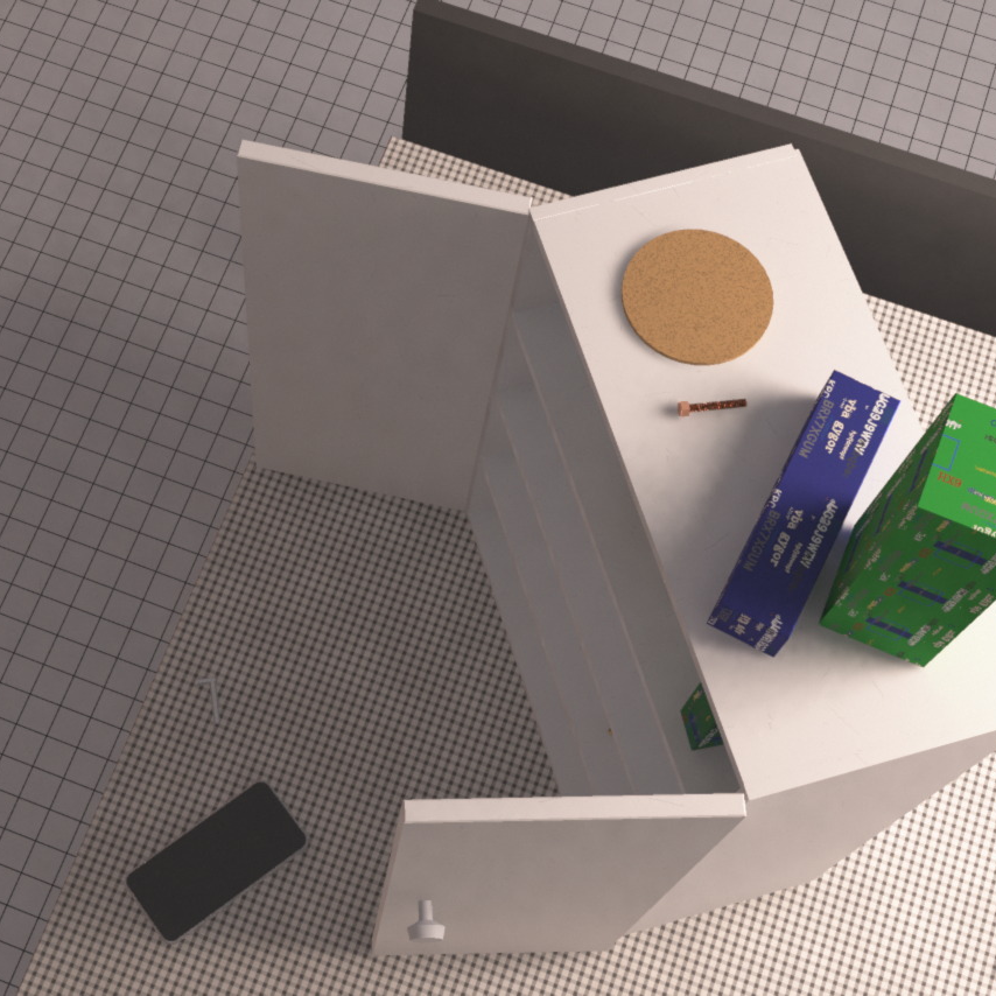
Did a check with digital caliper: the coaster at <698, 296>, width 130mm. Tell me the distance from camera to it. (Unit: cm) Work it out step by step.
Actual size = 13.0 cm (given)
Endpoints: (622, 297), (772, 297)
Size in pixels = 772 - 622 = 150 px
Focal length: about 1850 px
Depth = focal length * actual size / size in pixels = 1850 * 13.0 / 150 = 160.3 cm
